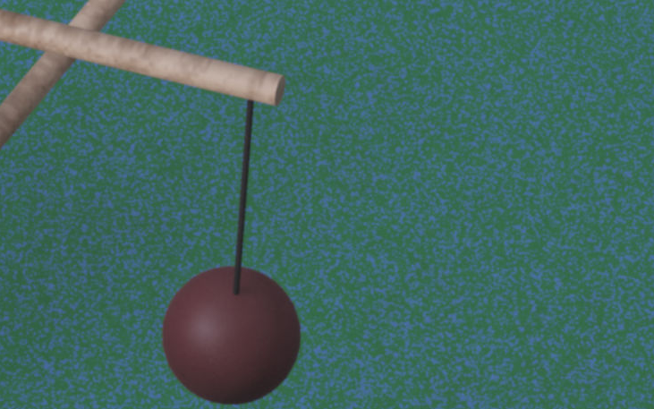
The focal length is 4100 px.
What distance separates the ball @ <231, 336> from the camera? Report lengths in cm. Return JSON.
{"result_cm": 115.4}
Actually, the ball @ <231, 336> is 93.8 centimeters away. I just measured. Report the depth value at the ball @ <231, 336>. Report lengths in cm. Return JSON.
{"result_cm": 93.8}
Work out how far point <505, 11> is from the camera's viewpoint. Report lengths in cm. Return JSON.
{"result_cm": 127.2}
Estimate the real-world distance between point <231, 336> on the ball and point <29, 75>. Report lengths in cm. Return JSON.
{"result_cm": 8.4}
